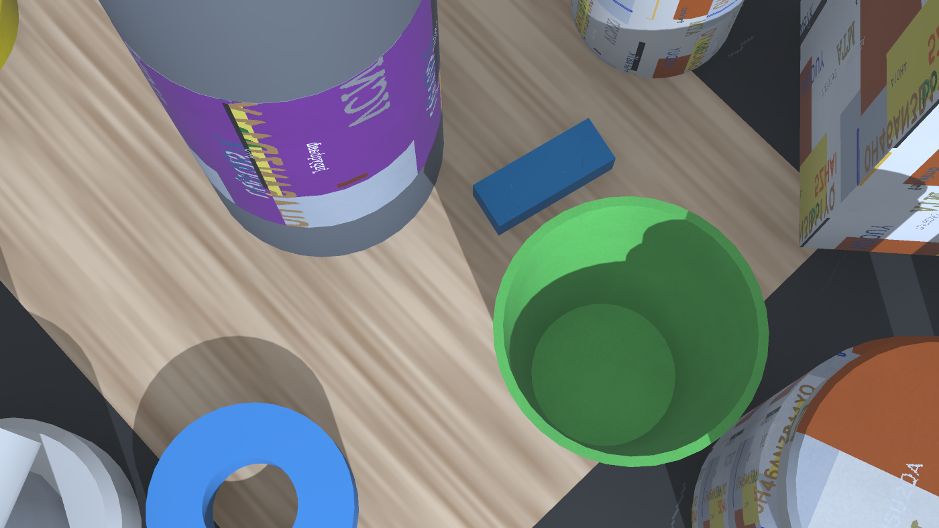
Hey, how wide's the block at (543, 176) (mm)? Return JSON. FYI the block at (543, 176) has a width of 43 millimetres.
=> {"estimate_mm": 43}
